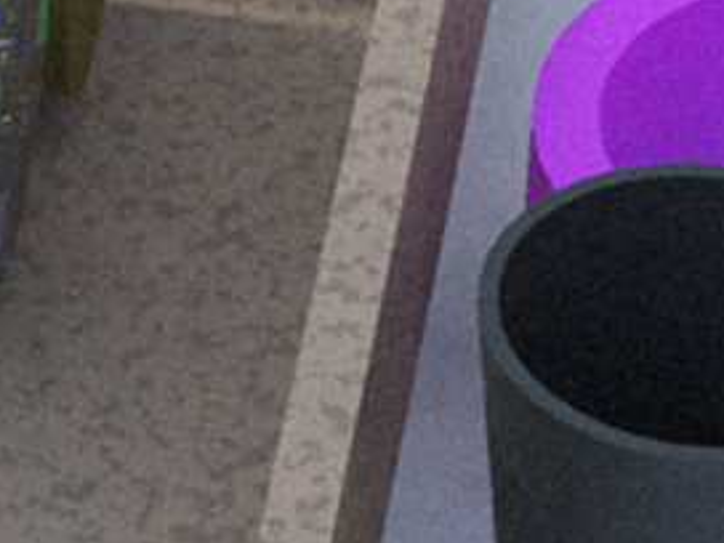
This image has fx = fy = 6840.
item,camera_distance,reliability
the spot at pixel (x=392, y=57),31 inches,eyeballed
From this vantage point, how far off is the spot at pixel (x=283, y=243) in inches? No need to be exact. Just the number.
45

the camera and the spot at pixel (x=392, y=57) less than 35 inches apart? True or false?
false

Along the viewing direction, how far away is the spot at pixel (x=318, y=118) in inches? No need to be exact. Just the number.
46

